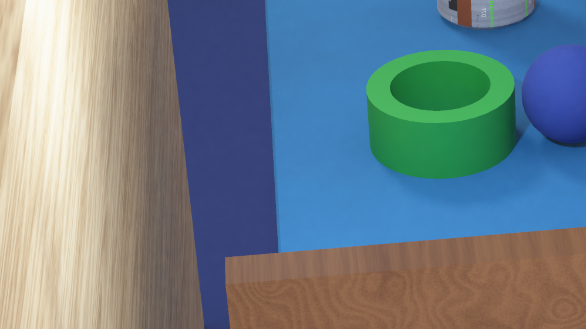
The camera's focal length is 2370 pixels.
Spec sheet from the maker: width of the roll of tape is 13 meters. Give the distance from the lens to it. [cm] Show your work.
13 meters can't be right, so I'll go by the picture.
Physical size ≈ 10.9 cm
Edge pixels: (368, 116), (515, 111)
Size in pixels = √((515 − 368)² + (116 − 111)²) = 147 px
Distance from the camera = focal length × physical size ÷ size in pixels = 2370 × 10.9 ÷ 147 = 175.7 cm
